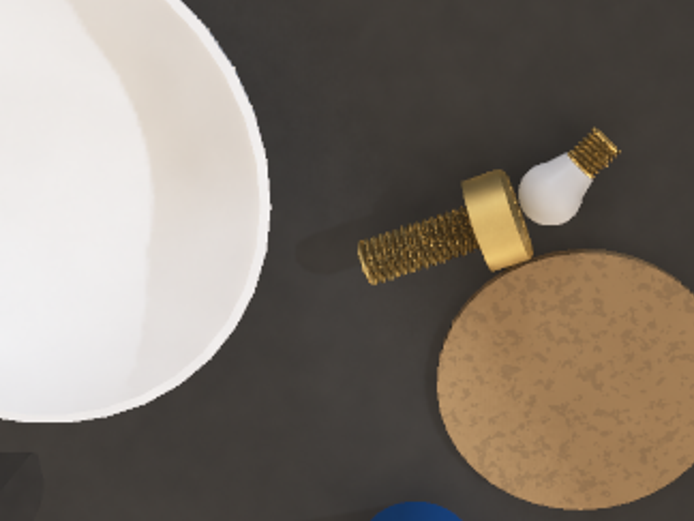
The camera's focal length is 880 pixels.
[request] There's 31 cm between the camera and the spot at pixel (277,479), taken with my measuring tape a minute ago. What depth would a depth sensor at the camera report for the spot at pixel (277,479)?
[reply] The depth is 31 cm.
